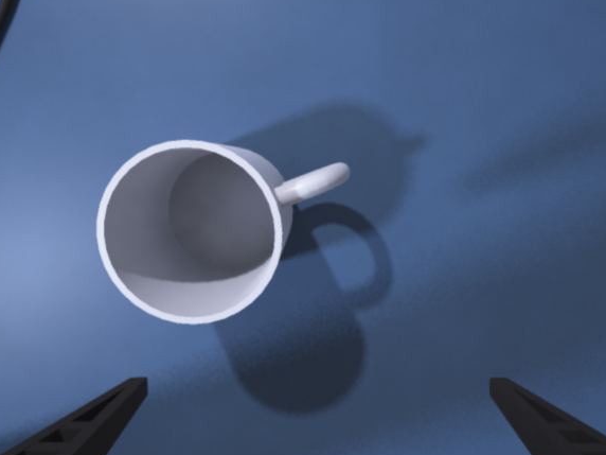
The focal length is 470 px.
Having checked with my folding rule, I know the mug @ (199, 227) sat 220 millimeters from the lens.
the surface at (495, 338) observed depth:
227 millimeters
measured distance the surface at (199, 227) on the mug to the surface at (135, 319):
57 millimeters
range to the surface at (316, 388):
233 millimeters
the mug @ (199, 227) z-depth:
220 millimeters
